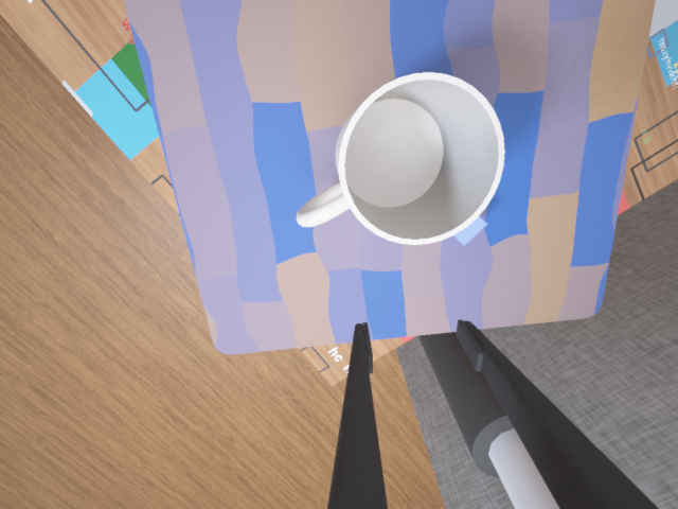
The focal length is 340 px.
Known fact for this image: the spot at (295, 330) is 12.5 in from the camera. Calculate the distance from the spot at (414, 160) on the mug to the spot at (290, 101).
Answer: 4.1 in
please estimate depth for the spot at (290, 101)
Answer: 10 in
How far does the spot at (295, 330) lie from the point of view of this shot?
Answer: 12.5 in
